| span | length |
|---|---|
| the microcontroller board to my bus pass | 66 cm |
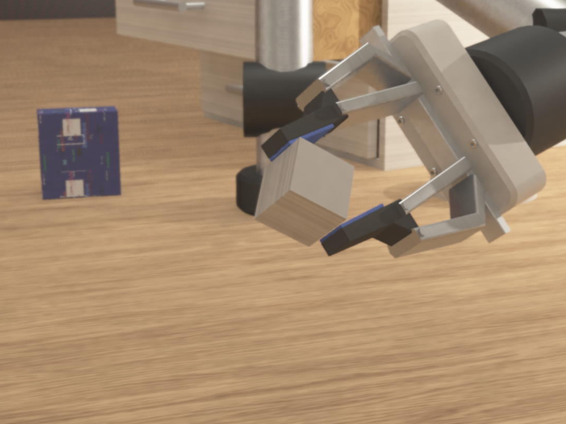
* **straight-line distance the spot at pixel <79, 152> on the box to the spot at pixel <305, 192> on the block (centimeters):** 57.4
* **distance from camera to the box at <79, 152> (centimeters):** 101.2
